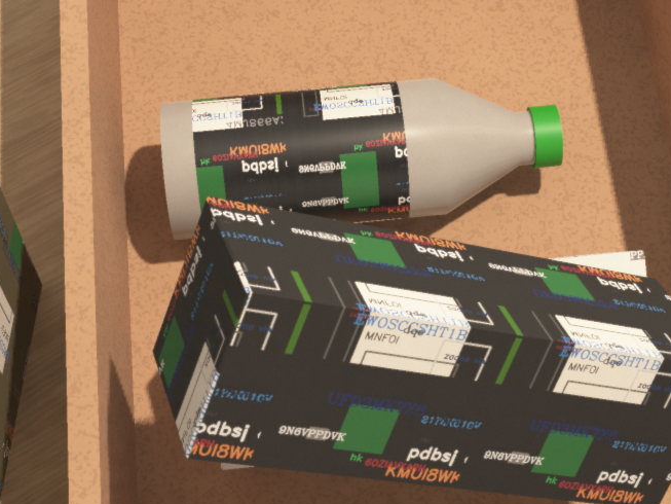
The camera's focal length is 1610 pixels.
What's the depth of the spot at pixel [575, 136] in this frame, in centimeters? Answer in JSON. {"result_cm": 81.7}
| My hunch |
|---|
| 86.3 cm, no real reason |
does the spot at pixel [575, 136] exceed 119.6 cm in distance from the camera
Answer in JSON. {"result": false}
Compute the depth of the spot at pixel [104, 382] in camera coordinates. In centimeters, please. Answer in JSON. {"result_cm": 65.7}
